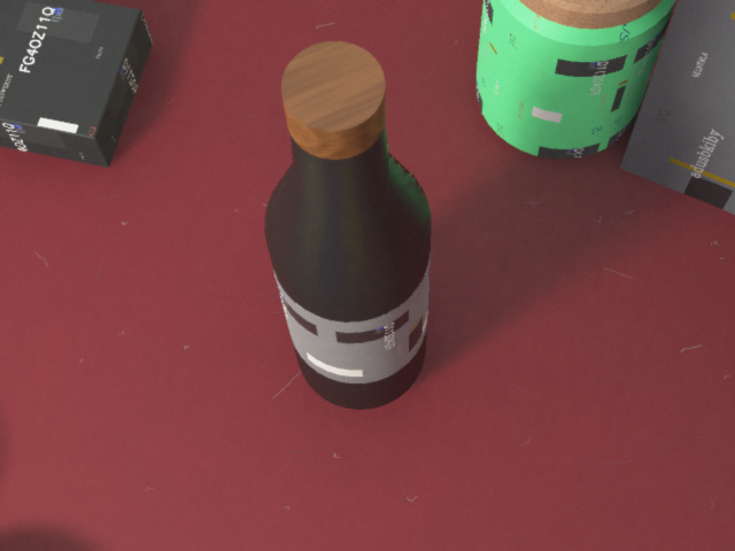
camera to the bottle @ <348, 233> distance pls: About 15.7 inches.
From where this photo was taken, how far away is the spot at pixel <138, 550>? About 20.8 inches.
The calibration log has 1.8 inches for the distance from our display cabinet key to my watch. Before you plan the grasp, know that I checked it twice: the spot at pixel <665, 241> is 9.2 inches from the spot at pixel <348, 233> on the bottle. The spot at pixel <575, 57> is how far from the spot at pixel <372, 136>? About 7.2 inches.
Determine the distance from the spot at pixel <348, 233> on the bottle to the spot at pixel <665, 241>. 9.2 inches.
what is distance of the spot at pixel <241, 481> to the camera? About 21.3 inches.
